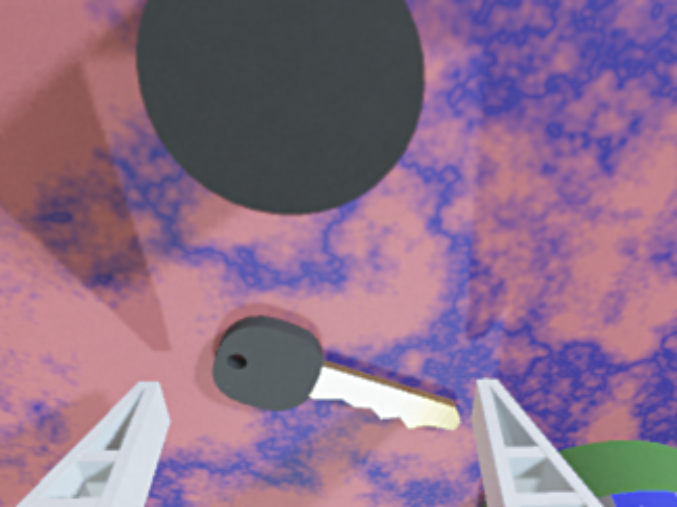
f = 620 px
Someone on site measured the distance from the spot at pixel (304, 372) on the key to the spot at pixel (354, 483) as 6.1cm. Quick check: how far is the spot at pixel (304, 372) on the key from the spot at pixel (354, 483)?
6.1cm.
